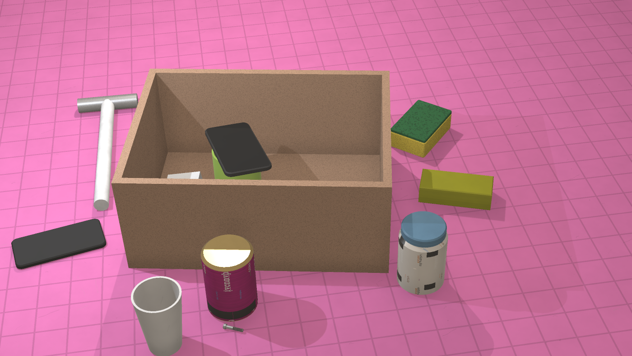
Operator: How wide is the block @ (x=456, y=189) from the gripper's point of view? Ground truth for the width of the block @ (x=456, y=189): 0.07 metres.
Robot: 0.07 metres wide.
